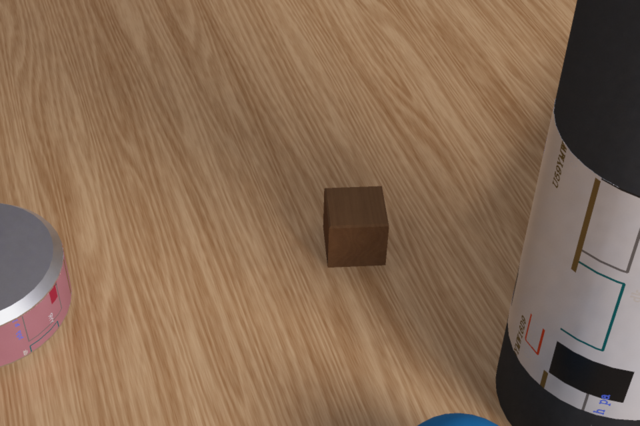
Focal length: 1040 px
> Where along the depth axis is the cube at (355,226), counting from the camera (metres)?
0.509
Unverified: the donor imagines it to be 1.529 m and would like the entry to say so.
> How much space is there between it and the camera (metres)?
0.509
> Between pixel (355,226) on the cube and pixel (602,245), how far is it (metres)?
0.168
